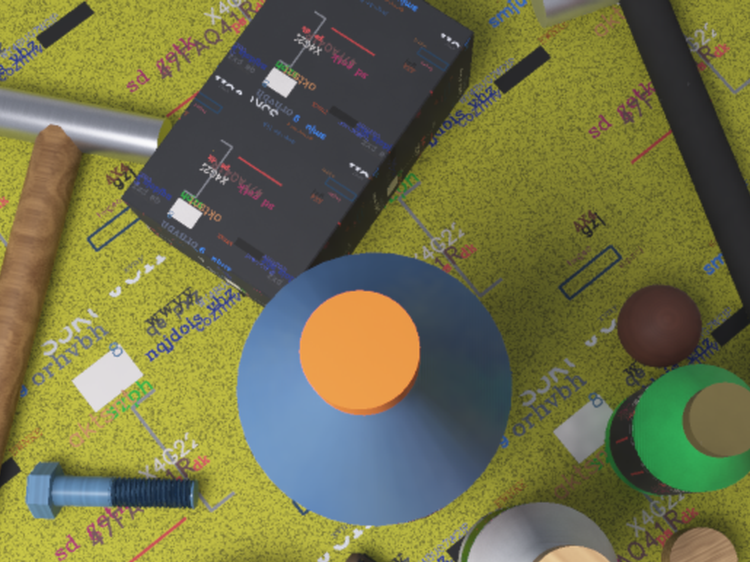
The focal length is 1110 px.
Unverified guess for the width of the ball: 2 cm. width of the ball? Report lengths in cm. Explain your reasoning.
Distance ≈ 55.8 cm
Opposite edges: (630, 355), (688, 297)
Apparent span = √((688 - 630)² + (355 - 297)²) = 82 px
Actual span = distance × apparent span / focal length = 55.8 × 82 / 1110 = 4.1 cm
